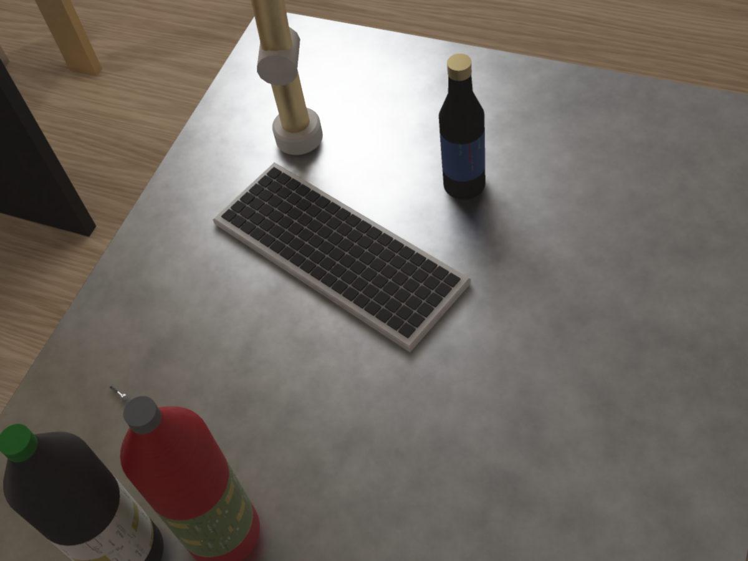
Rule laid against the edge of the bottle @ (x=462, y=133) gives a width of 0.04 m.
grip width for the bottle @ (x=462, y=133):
0.04 m.
